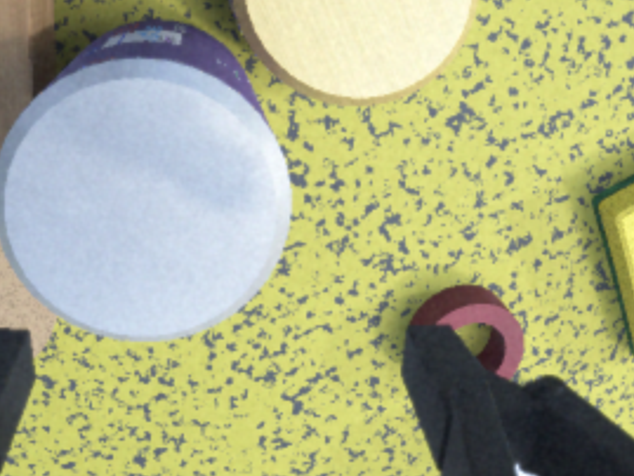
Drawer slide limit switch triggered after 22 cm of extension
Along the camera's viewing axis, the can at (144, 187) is 17 cm out.
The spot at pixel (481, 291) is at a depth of 32 cm.
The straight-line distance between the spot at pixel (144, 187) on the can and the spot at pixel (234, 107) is 3 cm.
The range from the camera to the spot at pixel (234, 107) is 17 cm.
